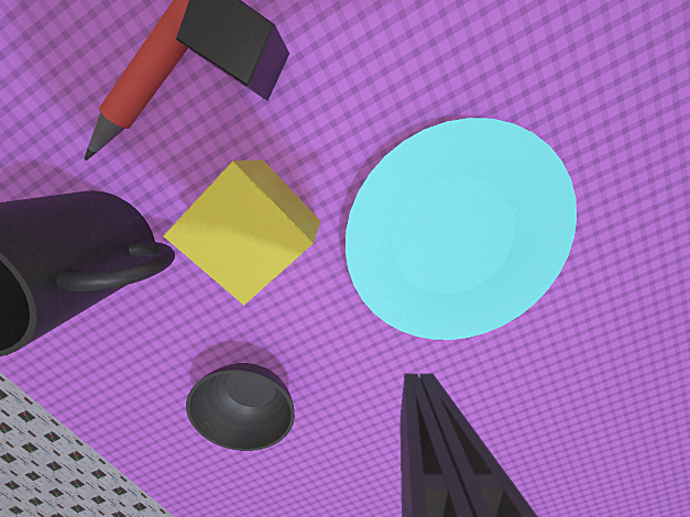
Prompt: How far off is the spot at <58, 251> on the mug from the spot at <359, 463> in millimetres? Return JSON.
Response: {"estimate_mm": 314}

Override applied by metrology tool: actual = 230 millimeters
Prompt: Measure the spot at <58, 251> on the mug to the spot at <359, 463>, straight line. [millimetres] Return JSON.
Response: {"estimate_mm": 230}

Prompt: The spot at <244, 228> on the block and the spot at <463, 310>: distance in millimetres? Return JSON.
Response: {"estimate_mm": 128}

